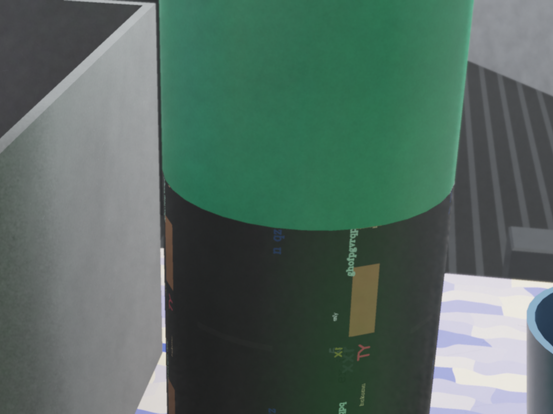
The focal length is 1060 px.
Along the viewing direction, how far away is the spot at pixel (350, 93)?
26.6 cm.

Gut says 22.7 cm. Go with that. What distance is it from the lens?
26.6 cm.

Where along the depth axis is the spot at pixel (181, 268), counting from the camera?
30.9 cm.

